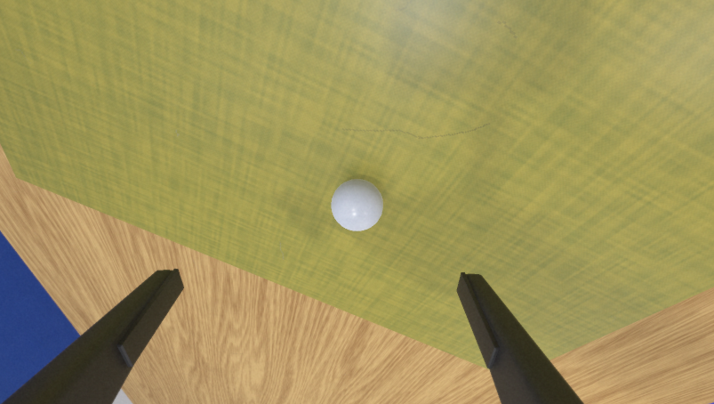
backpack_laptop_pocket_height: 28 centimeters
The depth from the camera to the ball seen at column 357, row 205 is 16 centimeters.
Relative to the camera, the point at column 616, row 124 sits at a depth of 14 centimeters.
